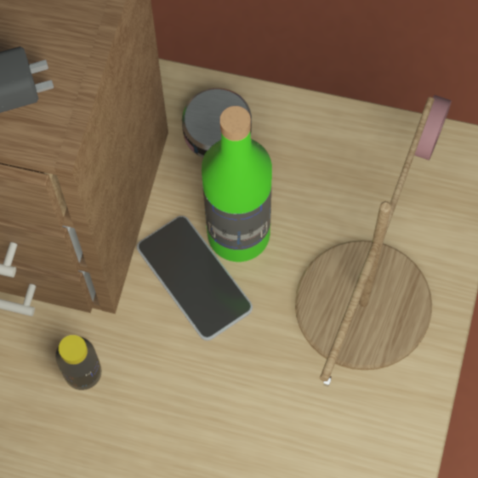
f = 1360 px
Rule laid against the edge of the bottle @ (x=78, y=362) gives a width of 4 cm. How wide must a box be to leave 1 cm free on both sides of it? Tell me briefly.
It works out to 6 cm.
